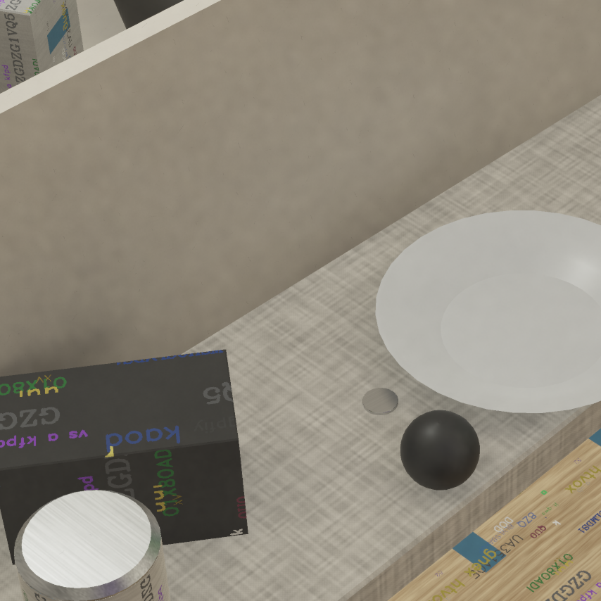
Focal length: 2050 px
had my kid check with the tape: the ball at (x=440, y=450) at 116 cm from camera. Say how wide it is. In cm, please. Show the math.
Depth = 116.0 cm (from the question)
Opposite edges: (400, 450), (479, 450)
Size in pixels = 479 − 400 = 79 px
Real size = depth × size in pixels / focal length = 116.0 × 79 / 2050 = 4.5 cm
